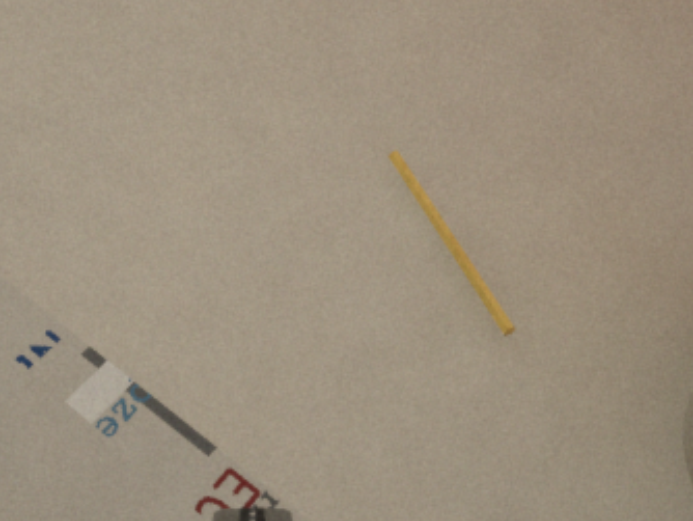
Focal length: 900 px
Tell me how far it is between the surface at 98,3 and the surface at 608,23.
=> ~0.2 m
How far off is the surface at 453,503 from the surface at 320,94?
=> ~0.15 m
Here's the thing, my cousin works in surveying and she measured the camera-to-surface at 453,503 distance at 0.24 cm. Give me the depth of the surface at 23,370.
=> ~0.241 m
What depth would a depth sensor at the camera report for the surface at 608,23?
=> ~0.361 m
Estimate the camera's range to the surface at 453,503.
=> 0.24 cm can't be right. It looks like about 0.238 m.
